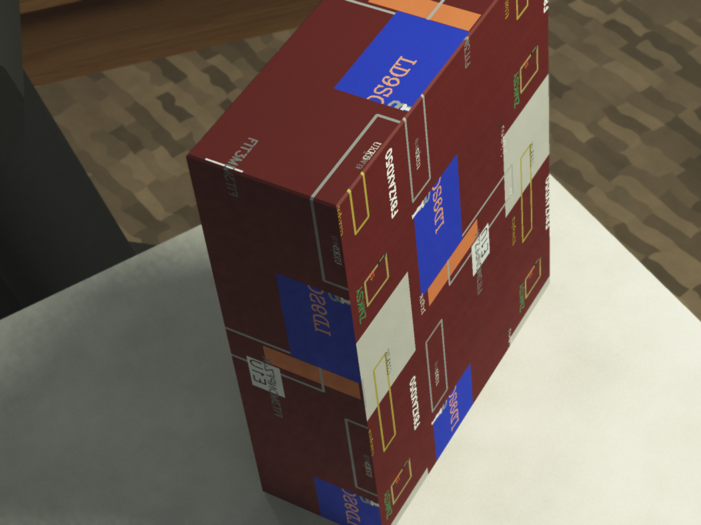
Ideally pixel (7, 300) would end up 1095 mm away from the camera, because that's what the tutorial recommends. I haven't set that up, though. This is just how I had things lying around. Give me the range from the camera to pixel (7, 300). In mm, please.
1135 mm.
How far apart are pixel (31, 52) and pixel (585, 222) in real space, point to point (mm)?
1808 mm.
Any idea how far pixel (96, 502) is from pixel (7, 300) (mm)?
447 mm.
